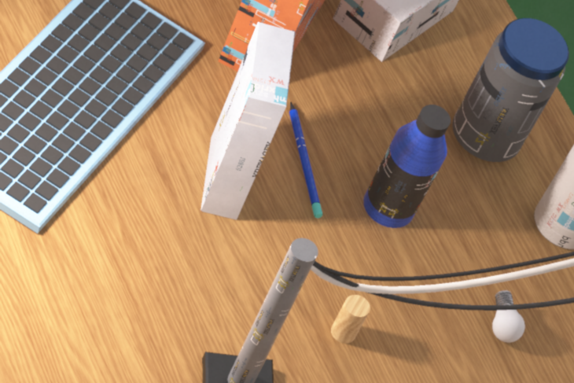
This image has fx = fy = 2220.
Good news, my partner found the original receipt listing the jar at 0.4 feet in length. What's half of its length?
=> It works out to 0.2 feet.
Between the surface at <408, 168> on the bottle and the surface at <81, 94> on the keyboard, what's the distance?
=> Straight line: 0.8 feet.
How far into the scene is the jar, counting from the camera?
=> The depth is 5.5 feet.
